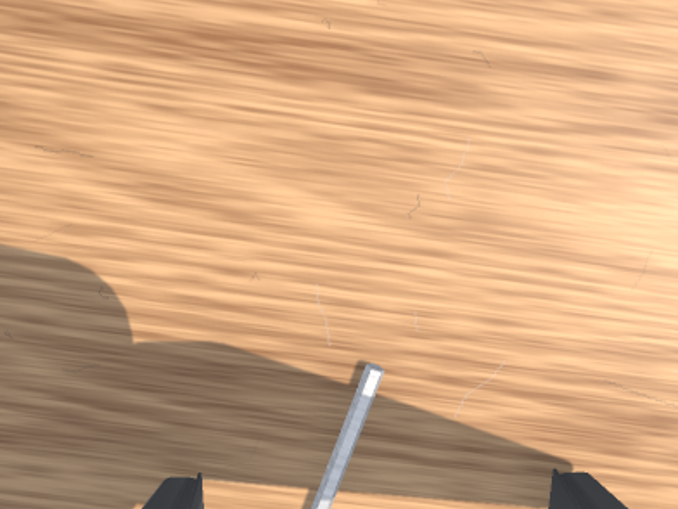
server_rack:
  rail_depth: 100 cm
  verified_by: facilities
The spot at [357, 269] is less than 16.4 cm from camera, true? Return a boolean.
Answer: true
